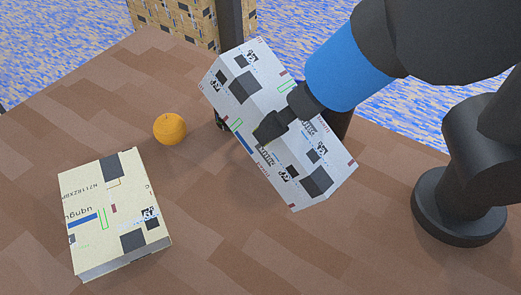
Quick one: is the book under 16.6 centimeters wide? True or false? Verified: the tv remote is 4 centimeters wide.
True
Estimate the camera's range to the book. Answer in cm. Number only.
60
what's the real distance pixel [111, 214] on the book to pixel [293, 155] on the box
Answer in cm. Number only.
33.1
